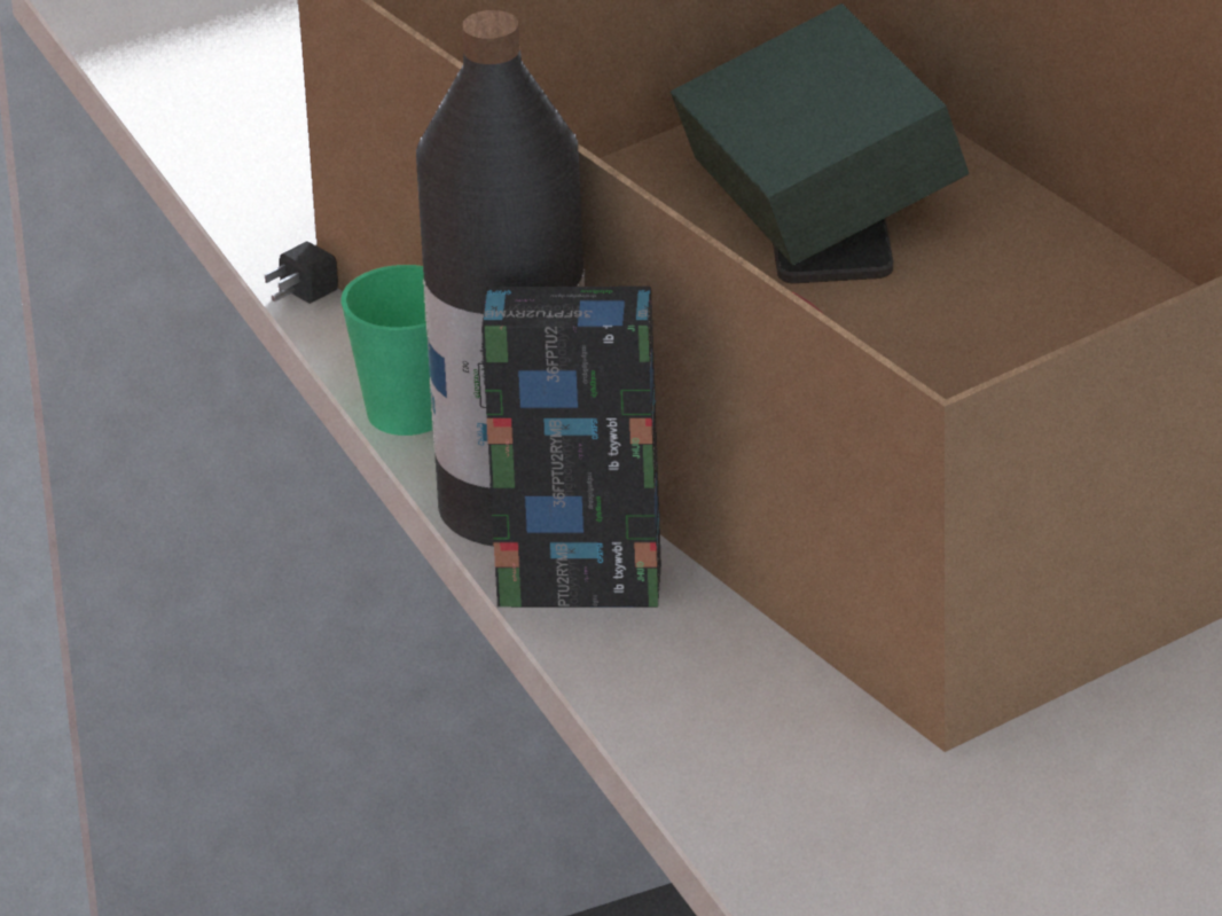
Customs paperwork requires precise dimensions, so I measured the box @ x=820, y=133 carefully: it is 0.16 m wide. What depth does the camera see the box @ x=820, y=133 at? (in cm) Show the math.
Actual size ~ 16.0 cm (as stated)
Edge pixels: (720, 184), (920, 80)
Size in pixels = sqrt((920 - 720)**2 + (184 - 80)**2) = 225 px
Focal length ~ 5610 px
Distance = focal length * actual size / size in pixels = 5610 * 16.0 / 225 = 398.9 cm
